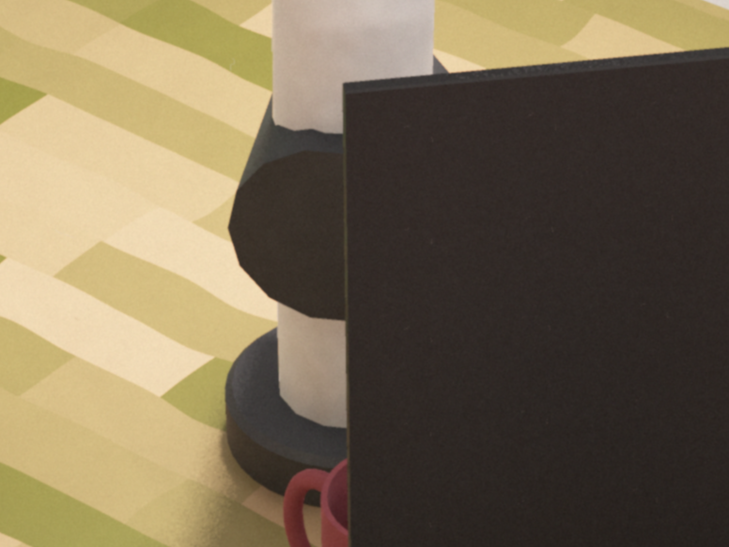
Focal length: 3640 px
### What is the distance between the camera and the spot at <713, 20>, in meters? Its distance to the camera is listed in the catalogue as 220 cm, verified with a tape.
That's 2.2 meters.

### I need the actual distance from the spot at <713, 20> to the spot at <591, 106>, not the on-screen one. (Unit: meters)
Straight line: 0.77 meters.

